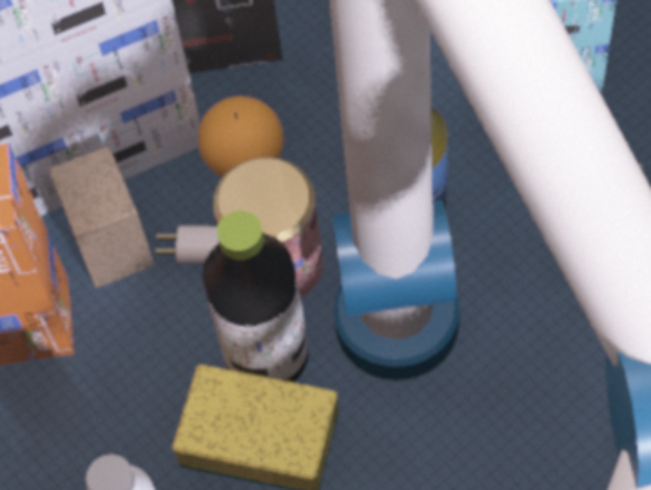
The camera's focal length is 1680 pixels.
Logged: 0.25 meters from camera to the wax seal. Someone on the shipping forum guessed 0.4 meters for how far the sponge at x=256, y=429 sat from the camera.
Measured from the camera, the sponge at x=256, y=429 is 1.2 meters away.
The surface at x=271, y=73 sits 1.4 meters from the camera.
